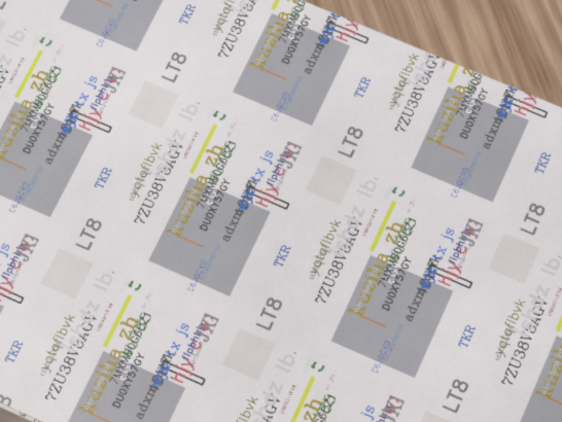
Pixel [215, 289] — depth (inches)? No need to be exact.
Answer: 22
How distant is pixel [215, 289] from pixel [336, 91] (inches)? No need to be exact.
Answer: 3
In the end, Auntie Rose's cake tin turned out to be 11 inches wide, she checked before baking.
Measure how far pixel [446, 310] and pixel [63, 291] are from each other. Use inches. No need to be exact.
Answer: 4
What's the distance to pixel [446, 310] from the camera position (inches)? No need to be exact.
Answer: 22
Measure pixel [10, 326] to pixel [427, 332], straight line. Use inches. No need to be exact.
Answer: 5
